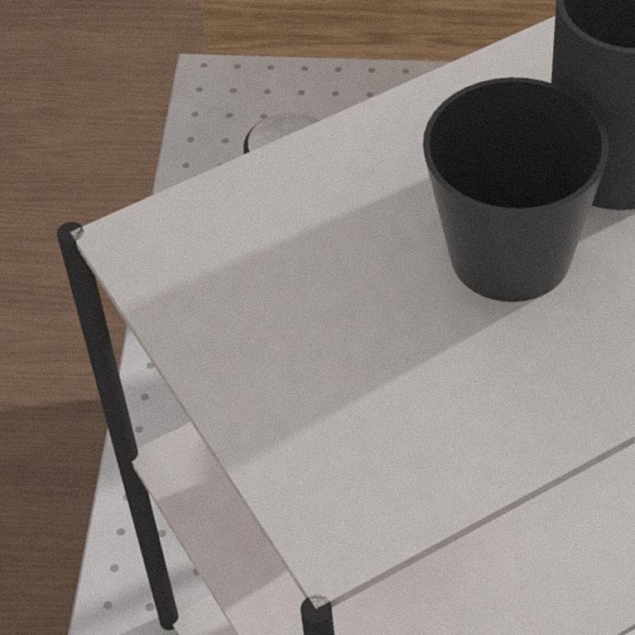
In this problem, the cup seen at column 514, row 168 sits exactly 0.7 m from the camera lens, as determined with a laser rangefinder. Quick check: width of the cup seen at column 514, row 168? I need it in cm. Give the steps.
Distance = 70.0 cm (your figure)
Edge pixels: (437, 207), (605, 165)
Apparent size = √((605 - 437)² + (207 - 165)²) = 173 px
Focal length ≈ 1810 px
True size = distance × apparent size / focal length = 70.0 × 173 / 1810 = 6.7 cm
